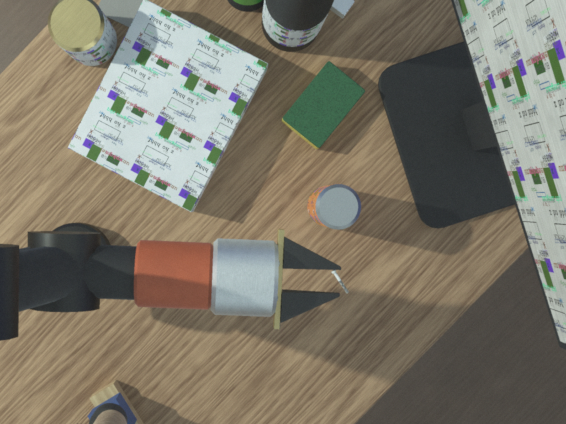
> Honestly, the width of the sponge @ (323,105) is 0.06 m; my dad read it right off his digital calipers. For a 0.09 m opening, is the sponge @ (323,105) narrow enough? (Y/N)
Y
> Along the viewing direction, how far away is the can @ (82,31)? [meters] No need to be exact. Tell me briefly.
Depth: 1.08 m.
